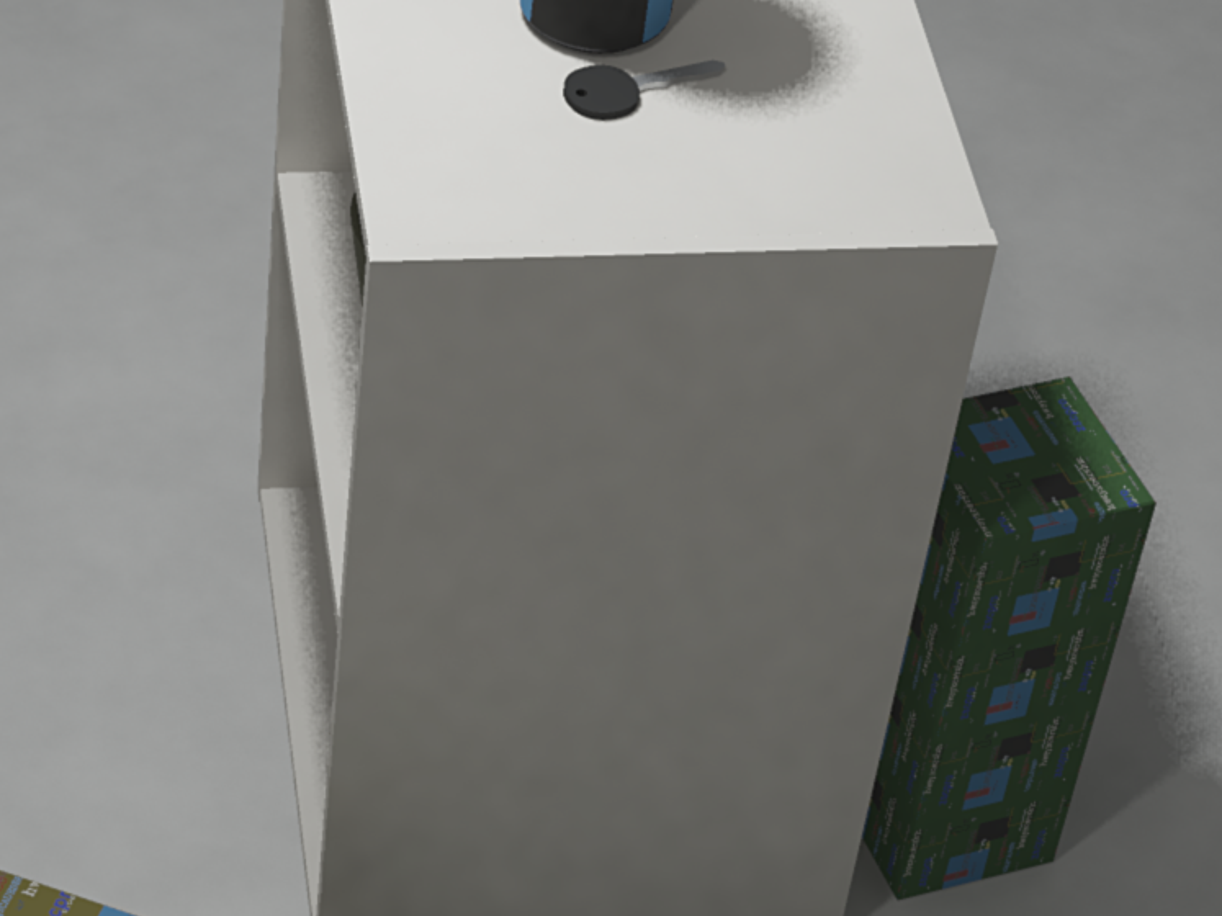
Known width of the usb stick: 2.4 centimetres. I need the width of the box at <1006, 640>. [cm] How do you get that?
Depth ≈ 144.7 cm
Edge pixels: (912, 622), (1108, 667)
Size in pixels = √((1108 − 912)² + (667 − 622)²) = 201 px
Focal length ≈ 3810 px
Real size = depth × size in pixels ÷ focal length = 144.7 × 201 ÷ 3810 = 7.6 cm
